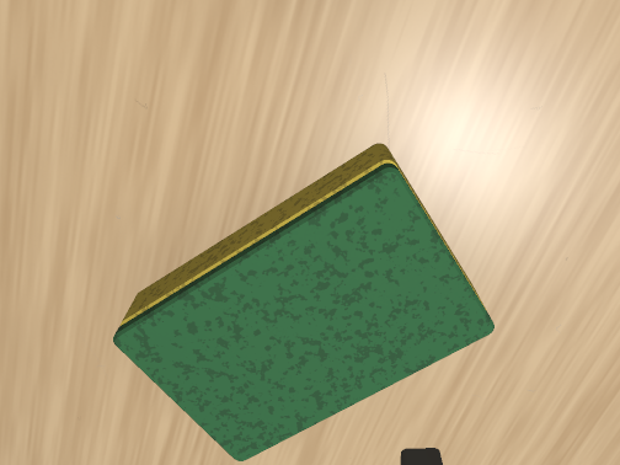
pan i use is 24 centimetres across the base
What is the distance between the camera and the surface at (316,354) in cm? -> About 17.2 centimetres
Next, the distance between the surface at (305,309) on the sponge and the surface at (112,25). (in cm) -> About 10.3 centimetres
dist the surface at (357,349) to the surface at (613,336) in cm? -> About 11 centimetres
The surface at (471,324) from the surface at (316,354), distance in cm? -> About 5.1 centimetres
